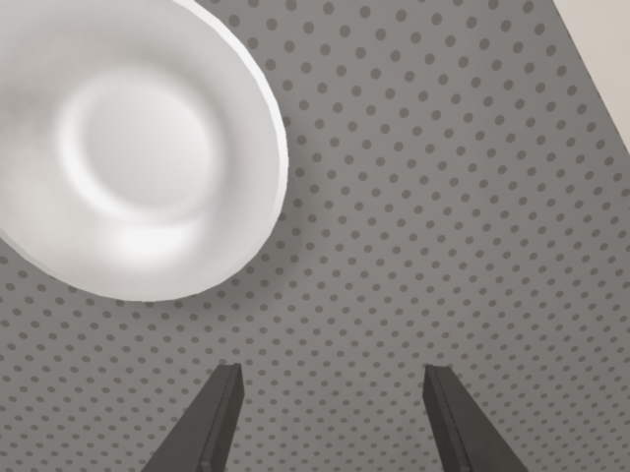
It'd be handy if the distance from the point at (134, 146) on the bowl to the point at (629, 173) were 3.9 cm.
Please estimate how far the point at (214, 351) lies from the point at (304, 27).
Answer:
Approx. 16.9 cm.
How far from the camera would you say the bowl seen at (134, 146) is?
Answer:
Approx. 16.1 cm.
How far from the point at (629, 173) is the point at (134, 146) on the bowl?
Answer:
Approx. 23.3 cm.
